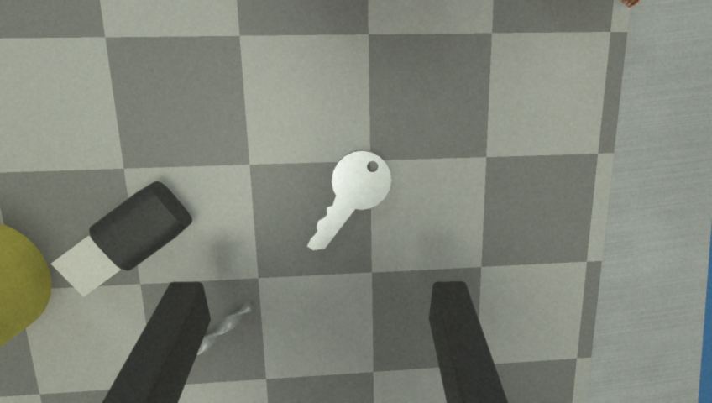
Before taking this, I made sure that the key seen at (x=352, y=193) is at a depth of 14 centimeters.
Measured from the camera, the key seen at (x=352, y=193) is 14 centimeters away.
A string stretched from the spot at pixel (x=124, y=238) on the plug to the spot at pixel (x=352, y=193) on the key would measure 7 centimeters.
